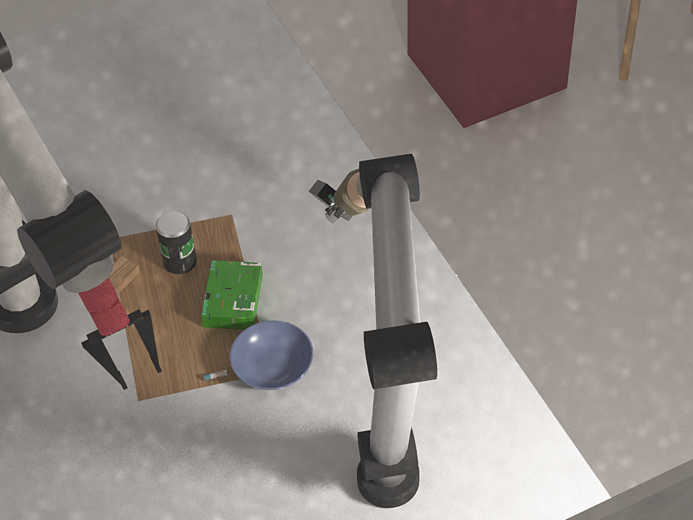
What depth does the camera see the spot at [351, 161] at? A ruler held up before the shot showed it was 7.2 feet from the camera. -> It's 7.2 feet away.
